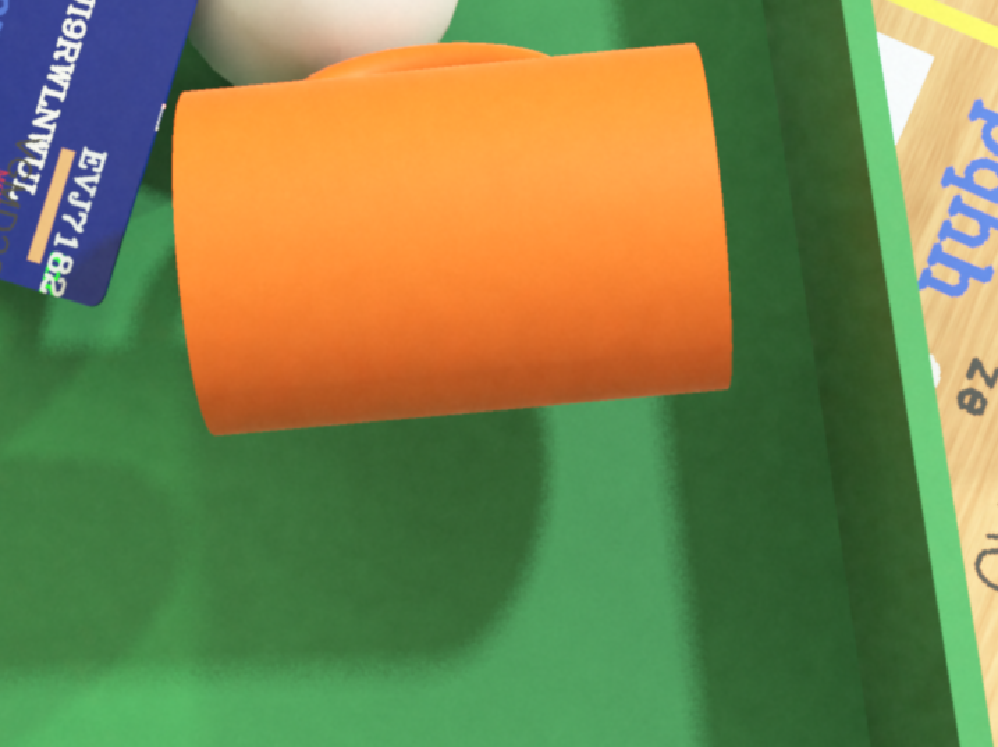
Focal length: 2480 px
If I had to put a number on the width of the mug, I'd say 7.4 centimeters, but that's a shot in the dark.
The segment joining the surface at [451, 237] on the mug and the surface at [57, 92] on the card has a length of 12.8 centimeters.
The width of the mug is 9.9 centimeters.
